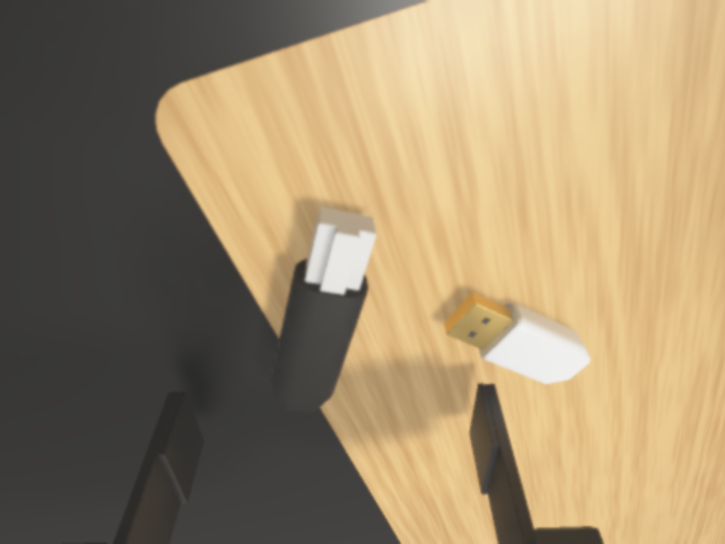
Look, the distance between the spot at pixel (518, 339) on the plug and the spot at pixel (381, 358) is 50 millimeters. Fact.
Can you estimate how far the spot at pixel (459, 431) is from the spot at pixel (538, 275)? 87 millimeters
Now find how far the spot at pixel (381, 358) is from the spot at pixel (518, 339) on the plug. Straight line: 50 millimeters.
